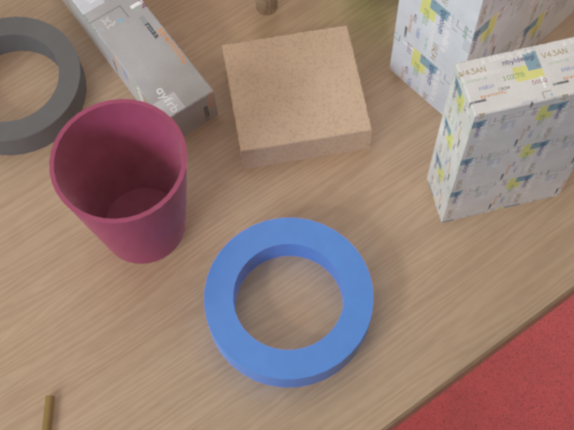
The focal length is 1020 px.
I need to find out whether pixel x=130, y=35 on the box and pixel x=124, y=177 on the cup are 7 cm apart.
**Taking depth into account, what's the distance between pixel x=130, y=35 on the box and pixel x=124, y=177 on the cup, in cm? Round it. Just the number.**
11

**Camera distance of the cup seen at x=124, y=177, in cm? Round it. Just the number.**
73

